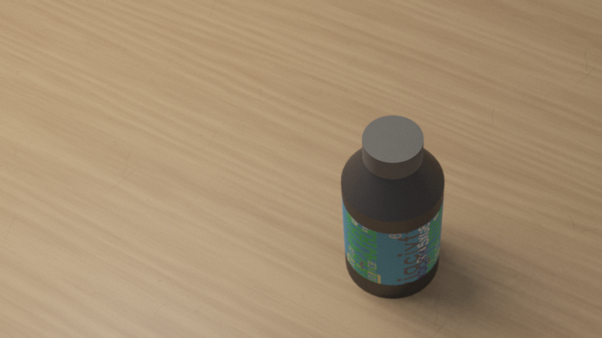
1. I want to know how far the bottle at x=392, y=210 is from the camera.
49.2 centimetres
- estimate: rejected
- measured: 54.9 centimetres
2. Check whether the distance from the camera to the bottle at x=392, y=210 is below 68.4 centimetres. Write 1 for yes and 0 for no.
1
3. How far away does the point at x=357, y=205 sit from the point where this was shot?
55.7 centimetres
